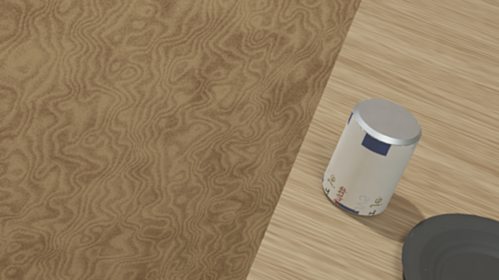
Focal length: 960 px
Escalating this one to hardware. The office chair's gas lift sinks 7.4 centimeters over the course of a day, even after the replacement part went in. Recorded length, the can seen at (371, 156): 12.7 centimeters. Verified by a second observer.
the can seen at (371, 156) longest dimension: 12.7 centimeters
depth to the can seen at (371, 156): 98.9 centimeters
